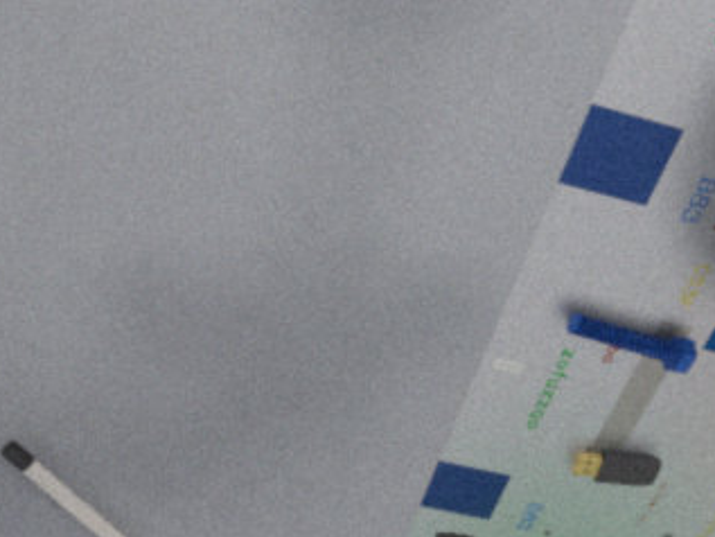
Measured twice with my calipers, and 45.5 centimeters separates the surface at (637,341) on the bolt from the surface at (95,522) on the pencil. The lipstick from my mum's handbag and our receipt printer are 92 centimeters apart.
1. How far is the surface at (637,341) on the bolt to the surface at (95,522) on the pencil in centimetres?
45.5
